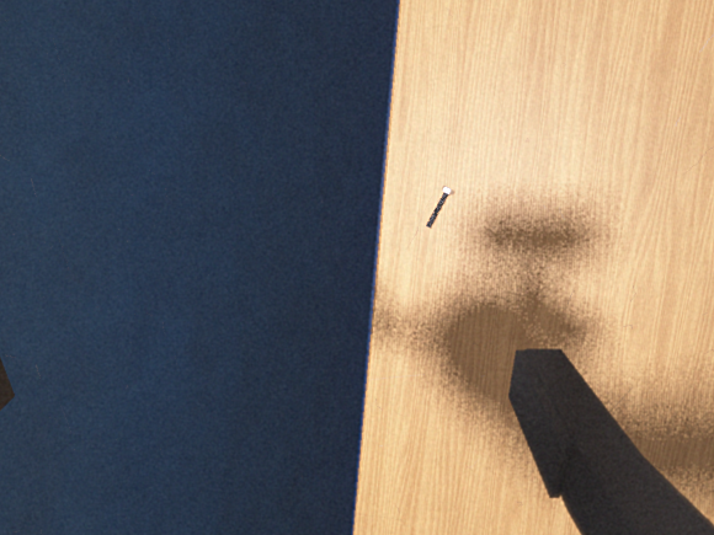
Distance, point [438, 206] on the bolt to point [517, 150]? 66 millimetres.
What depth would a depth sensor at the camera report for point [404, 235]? 363 millimetres.
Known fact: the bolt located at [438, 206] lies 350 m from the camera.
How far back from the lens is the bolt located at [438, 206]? It looks closer to 347 millimetres, so I'd double-check that 350 m.
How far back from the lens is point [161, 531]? 514 millimetres.
